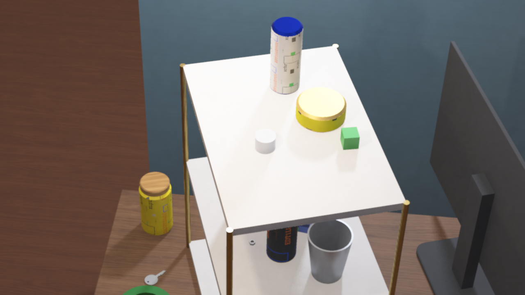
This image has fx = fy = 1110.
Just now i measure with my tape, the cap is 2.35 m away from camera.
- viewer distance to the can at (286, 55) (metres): 2.43
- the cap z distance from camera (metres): 2.35
